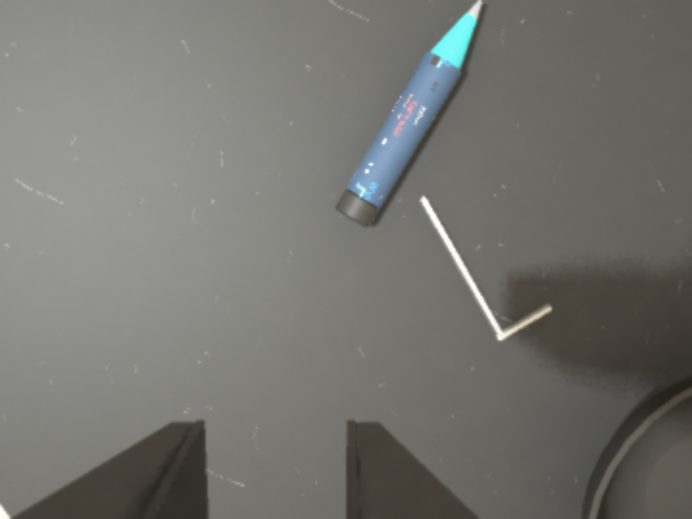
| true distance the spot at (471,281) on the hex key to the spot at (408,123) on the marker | 76 millimetres |
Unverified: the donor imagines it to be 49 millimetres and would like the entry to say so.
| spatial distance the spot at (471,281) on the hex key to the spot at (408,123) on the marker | 76 millimetres |
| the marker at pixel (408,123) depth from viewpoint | 321 millimetres |
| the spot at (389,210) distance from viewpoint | 342 millimetres |
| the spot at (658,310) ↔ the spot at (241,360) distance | 192 millimetres |
